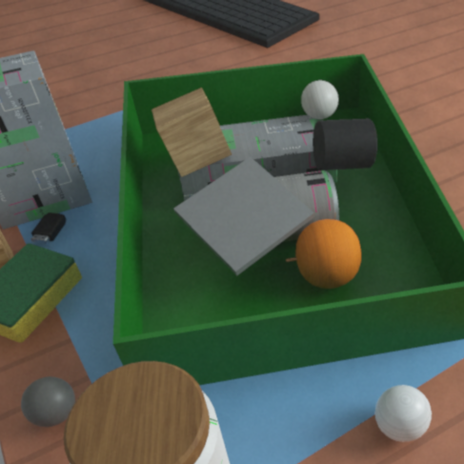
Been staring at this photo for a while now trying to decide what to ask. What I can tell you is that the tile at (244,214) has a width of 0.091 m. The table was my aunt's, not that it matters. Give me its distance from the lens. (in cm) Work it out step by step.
Physical span = 9.1 cm (your figure)
Edges: (204, 242), (281, 184)
Span in pixels = √((281 - 204)² + (242 - 184)²) = 96 px
Focal length ≈ 560 px
Distance from the camera = focal length · physical span / span in pixels = 560 · 9.1 / 96 = 53.1 cm
